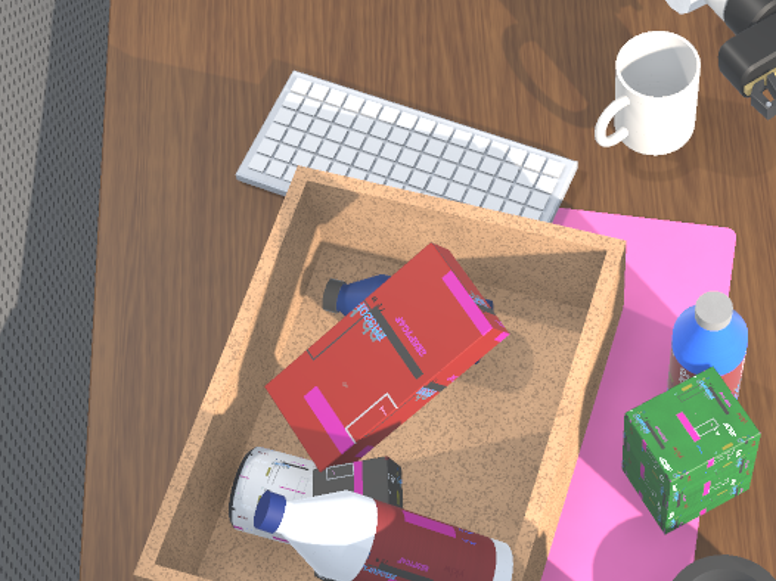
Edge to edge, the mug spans 0.08 meters.
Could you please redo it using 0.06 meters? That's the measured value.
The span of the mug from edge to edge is 0.06 meters.
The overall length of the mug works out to 0.09 meters.
